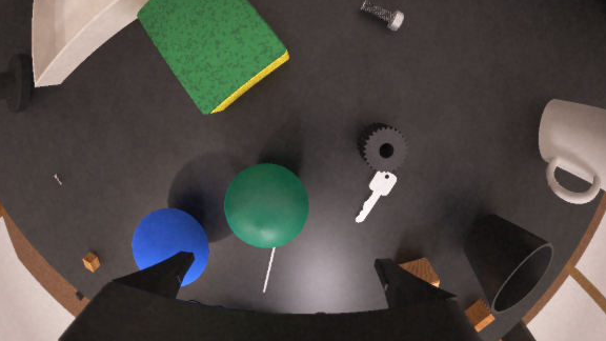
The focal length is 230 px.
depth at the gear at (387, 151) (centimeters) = 15.6
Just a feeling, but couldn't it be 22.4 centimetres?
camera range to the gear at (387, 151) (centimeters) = 15.6
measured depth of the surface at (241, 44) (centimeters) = 11.8
